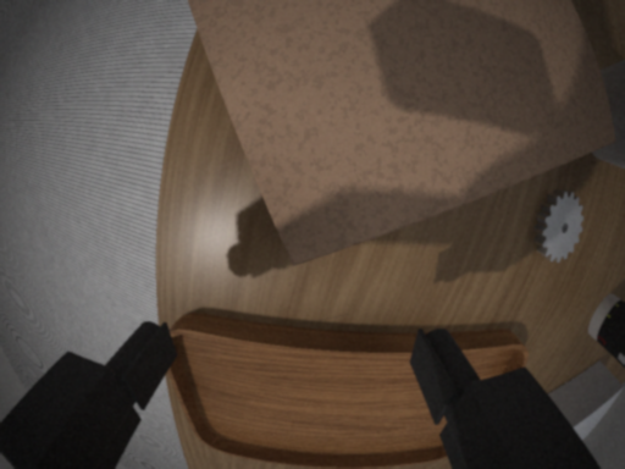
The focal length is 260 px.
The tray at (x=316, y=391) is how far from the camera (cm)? 16.2
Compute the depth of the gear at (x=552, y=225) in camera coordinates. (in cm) 11.1
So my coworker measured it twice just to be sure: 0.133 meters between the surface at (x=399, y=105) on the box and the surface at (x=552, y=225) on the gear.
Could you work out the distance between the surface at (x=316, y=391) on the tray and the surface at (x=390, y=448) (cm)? 12.7
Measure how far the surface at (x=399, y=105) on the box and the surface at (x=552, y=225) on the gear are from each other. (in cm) 13.3
